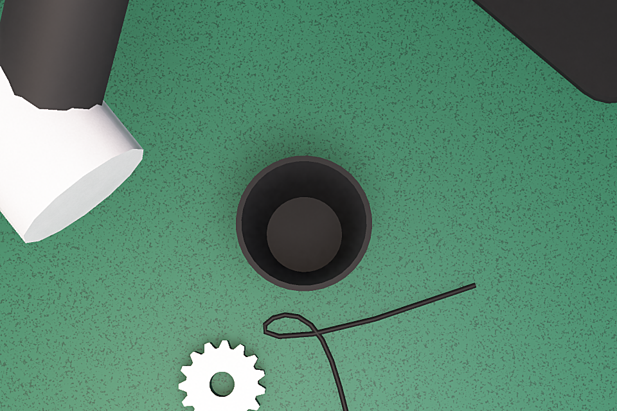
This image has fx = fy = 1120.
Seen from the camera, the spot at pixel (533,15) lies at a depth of 0.67 m.
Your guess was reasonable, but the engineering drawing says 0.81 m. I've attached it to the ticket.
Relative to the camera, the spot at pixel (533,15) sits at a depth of 0.81 m.
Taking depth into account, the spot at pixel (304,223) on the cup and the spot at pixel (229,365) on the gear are 0.113 m apart.
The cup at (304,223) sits 0.801 m from the camera.
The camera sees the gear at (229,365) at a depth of 0.774 m.
